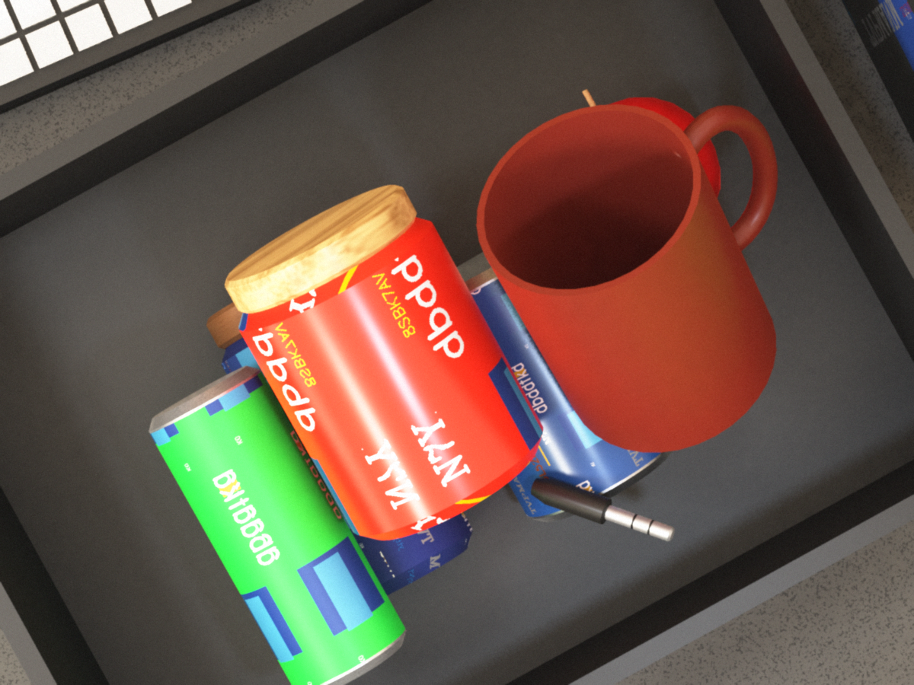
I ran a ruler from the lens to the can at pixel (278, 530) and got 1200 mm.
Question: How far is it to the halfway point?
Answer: 600 mm

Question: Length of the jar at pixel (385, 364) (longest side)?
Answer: about 141 mm

